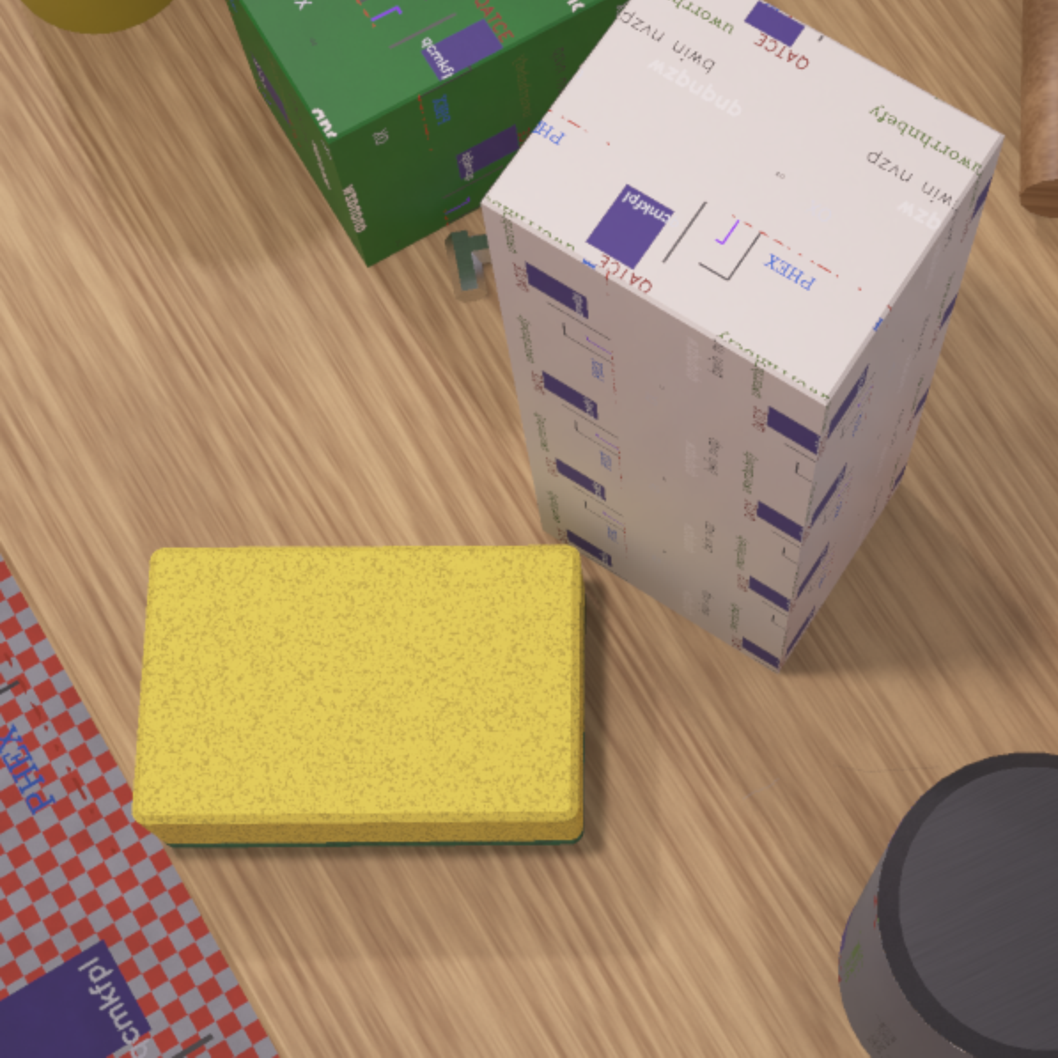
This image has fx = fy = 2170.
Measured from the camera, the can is 0.444 metres away.
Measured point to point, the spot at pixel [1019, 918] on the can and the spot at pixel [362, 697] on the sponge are 0.184 metres apart.
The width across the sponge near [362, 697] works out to 0.077 metres.
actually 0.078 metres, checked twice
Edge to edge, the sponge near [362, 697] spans 0.078 metres.
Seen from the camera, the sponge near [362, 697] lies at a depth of 0.553 metres.
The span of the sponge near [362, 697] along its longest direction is 0.113 metres.
